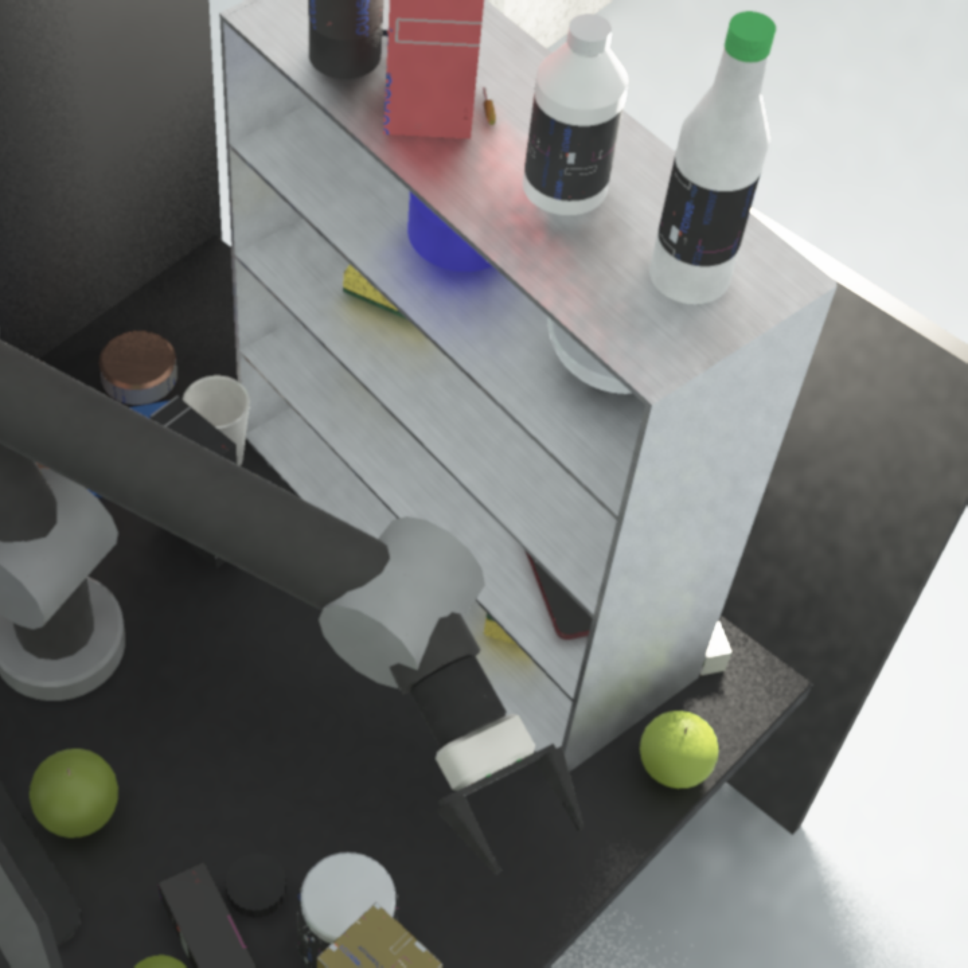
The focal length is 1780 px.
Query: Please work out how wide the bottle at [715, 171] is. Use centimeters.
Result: 5.8 cm
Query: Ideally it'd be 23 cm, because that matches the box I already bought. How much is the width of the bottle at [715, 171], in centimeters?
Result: 5.8 cm
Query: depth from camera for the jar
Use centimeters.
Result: 153.1 cm
